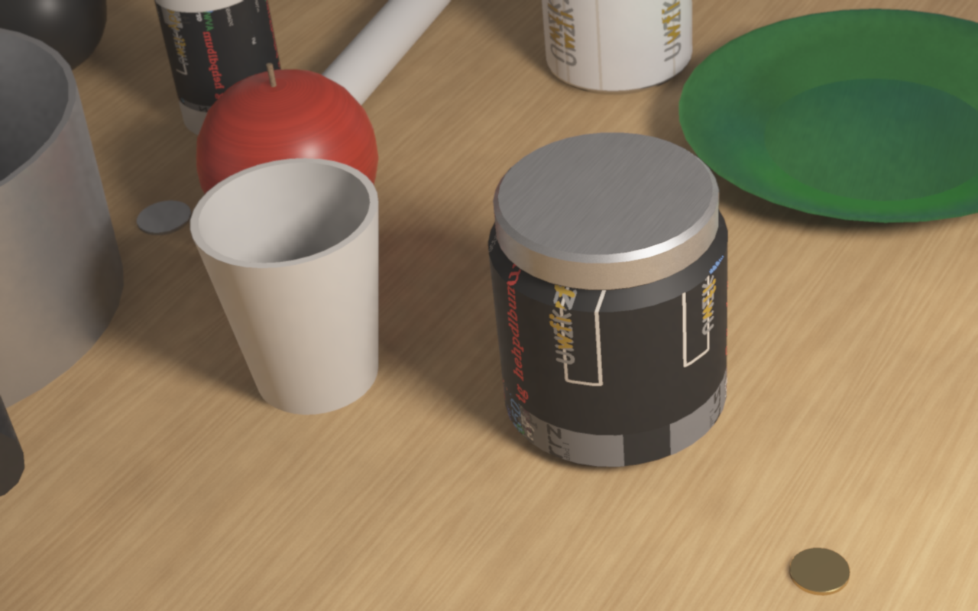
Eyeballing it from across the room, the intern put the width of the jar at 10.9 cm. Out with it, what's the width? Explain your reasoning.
Distance ≈ 55.9 cm
Opposite edges: (493, 299), (727, 299)
Span in pixels = 727 − 493 = 234 px
Focal length ≈ 1590 px
Physical span = distance × span in pixels ÷ focal length = 55.9 × 234 ÷ 1590 = 8.2 cm
